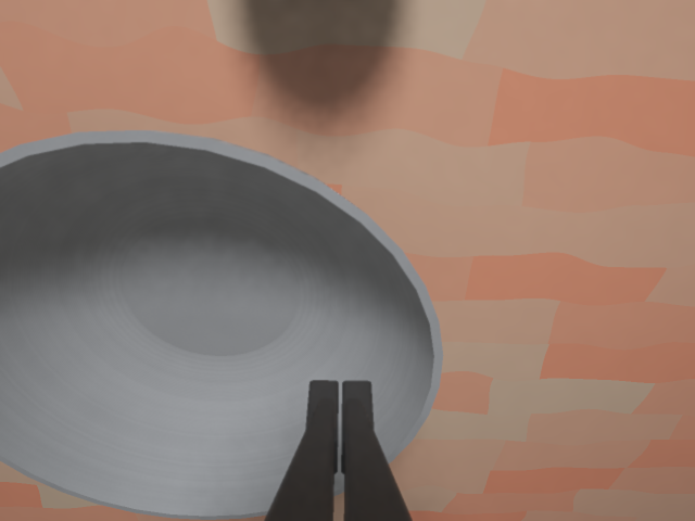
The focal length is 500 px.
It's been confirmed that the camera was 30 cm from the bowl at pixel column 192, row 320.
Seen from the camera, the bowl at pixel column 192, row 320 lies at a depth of 30 cm.
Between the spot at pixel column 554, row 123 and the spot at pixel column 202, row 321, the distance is 22.2 cm.
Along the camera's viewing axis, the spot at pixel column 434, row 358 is 23.1 cm out.
